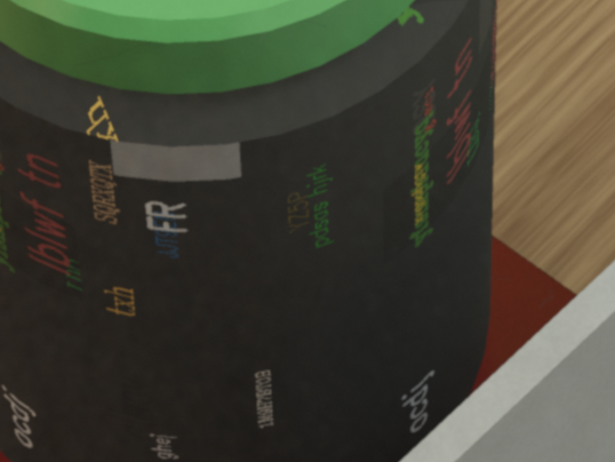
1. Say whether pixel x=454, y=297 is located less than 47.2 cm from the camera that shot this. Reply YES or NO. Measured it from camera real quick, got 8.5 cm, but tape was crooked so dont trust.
NO
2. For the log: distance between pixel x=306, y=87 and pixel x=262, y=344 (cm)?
5.3
